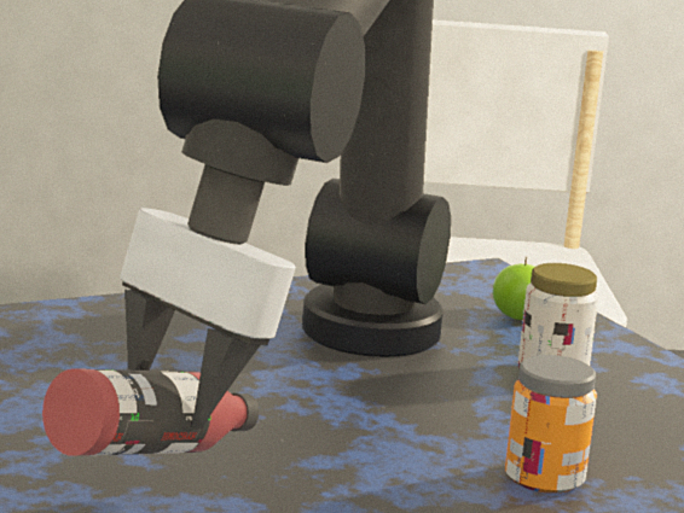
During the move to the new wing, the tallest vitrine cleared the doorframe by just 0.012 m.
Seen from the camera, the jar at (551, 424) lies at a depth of 1.34 m.
